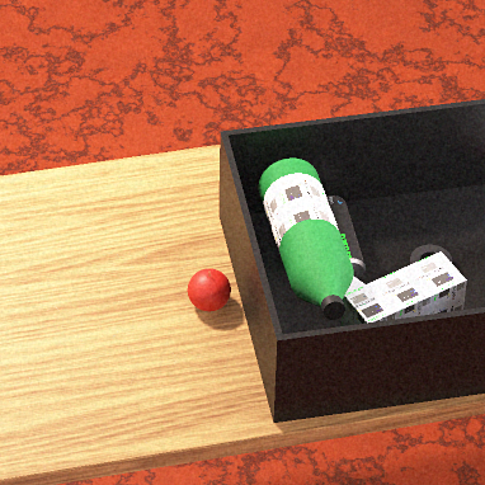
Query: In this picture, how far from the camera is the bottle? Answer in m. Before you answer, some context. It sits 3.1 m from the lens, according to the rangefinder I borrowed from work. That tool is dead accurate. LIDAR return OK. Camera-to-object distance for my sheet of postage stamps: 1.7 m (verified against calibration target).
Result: 3.1 m
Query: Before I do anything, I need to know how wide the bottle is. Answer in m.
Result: around 0.07 m
